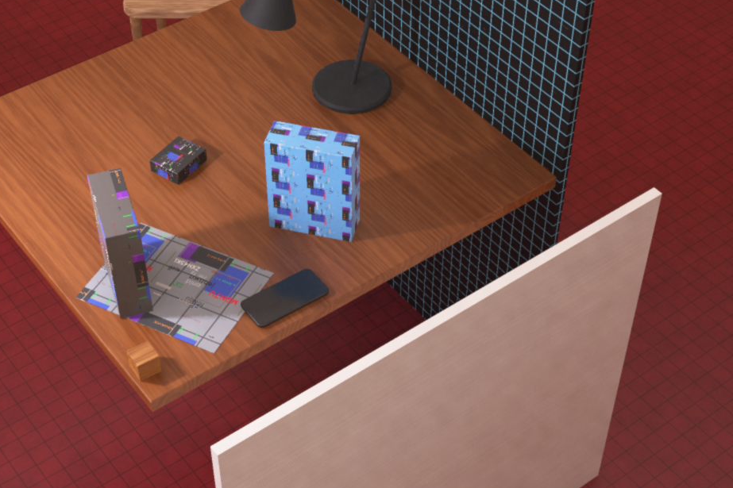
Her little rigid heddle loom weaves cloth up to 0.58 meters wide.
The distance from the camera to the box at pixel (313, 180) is 2.42 meters.
